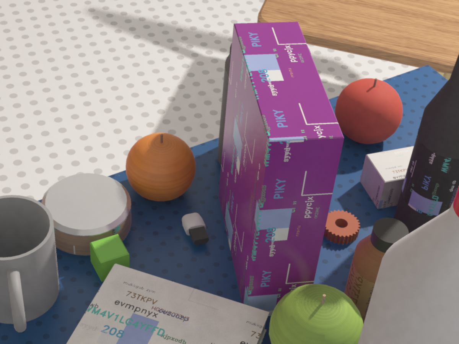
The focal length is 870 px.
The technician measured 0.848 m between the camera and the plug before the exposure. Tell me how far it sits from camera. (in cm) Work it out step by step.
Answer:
Depth ~ 84.8 cm, as given
No estimate is needed, so the answer is 84.8 cm.
